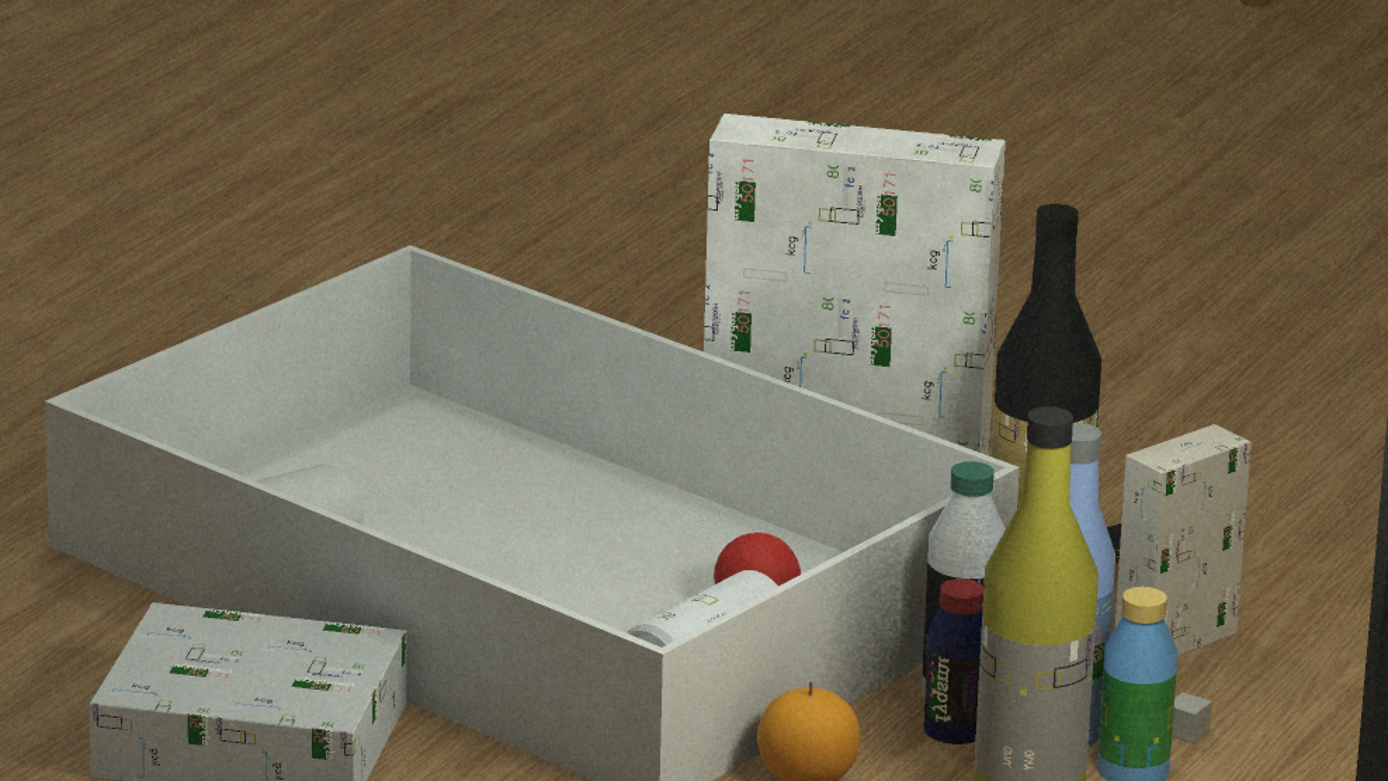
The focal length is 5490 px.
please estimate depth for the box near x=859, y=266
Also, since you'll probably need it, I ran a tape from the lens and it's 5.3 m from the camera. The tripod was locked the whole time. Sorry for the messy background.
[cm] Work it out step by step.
Distance from the camera = 530.0 cm, as given
Answer: 530.0 cm
